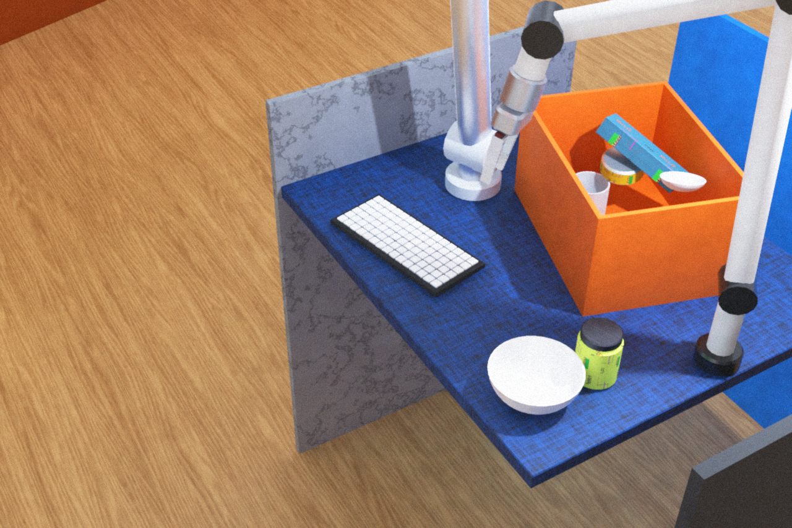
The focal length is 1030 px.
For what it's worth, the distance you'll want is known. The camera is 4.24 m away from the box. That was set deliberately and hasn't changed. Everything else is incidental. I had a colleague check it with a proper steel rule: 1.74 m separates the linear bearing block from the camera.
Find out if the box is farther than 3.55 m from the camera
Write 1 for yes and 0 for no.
1
